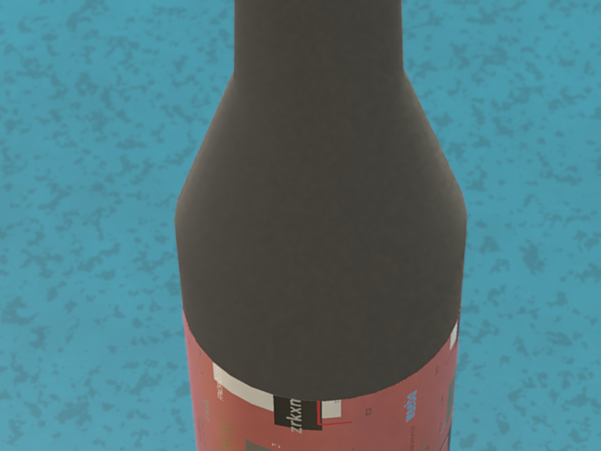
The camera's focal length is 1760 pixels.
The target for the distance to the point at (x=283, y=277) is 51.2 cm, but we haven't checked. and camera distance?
around 33.7 cm
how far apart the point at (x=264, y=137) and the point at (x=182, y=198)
around 3.8 cm
